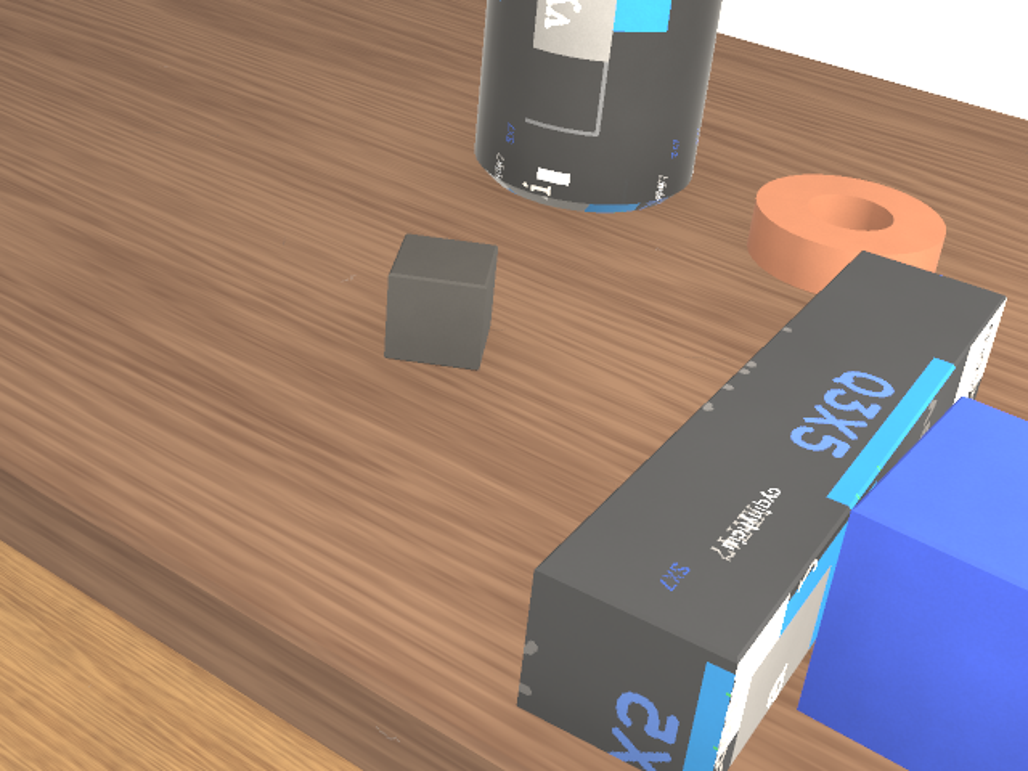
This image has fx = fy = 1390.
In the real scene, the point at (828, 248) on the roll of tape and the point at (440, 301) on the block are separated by 151 millimetres, point to point.
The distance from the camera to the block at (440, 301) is 417 millimetres.
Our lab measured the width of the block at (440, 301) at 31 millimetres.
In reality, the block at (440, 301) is 31 millimetres wide.
